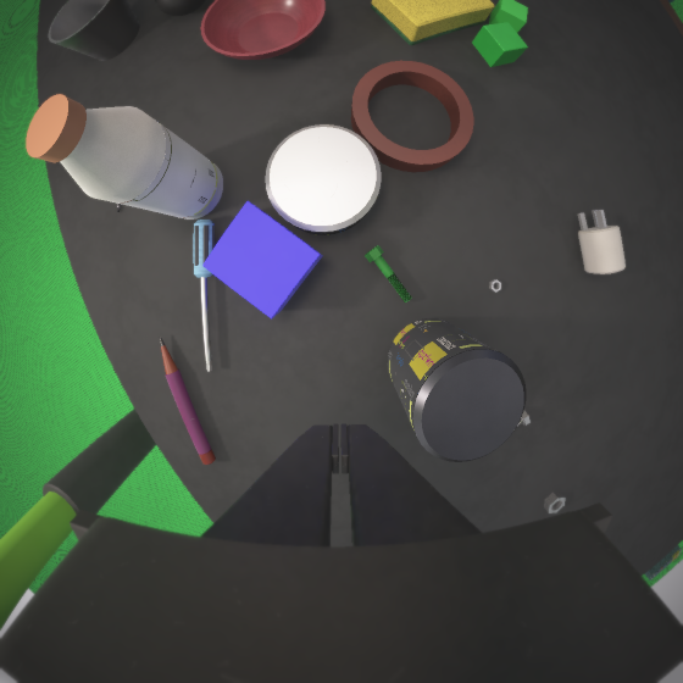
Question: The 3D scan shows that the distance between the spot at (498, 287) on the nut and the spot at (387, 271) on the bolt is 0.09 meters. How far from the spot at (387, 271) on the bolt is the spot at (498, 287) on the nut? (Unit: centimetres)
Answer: 9

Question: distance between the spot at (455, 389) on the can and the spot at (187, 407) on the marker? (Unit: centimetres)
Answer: 20.4

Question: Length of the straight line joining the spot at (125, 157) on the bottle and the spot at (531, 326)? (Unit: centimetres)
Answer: 29.3

